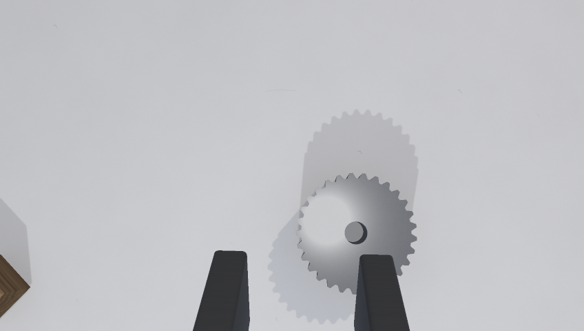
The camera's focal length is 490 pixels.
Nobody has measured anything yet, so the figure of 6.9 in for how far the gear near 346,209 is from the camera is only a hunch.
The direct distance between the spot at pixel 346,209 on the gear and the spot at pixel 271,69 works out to 3.1 in.
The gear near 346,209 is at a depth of 8.1 in.
